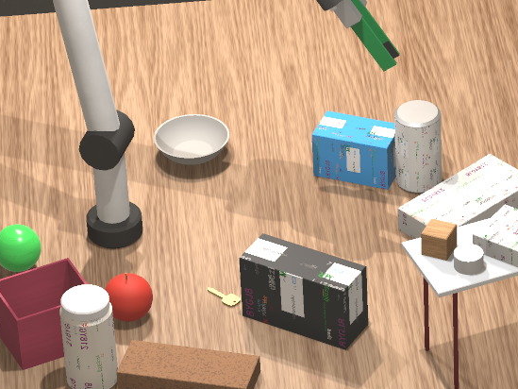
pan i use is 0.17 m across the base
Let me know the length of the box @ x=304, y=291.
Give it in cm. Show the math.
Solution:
Depth ≈ 476.2 cm
Edge pixels: (240, 269), (367, 312)
Size in the image = √((367 - 240)² + (312 - 269)²) = 134 px
Focal length ≈ 3500 px
Physical size = depth · size in the image / focal length = 476.2 · 134 / 3500 = 18.2 cm
